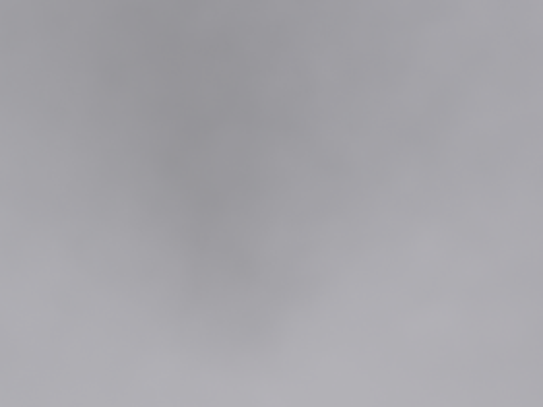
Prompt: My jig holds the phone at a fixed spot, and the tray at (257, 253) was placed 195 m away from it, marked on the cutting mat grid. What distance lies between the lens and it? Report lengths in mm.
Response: Roughly 195 millimetres. The 195 m figure must have the wrong number or unit.

